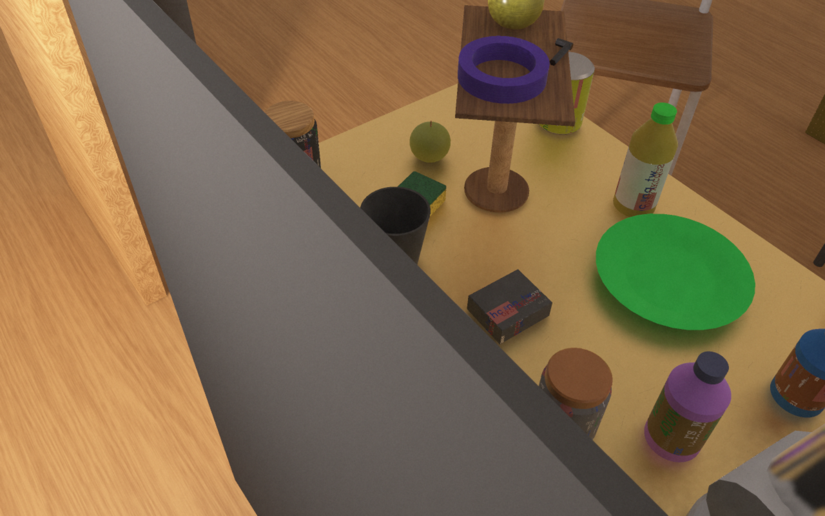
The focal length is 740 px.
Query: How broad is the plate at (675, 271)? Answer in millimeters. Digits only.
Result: 202
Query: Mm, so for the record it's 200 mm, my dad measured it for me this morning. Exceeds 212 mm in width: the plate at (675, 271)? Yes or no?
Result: No
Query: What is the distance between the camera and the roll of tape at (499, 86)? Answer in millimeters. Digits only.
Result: 833
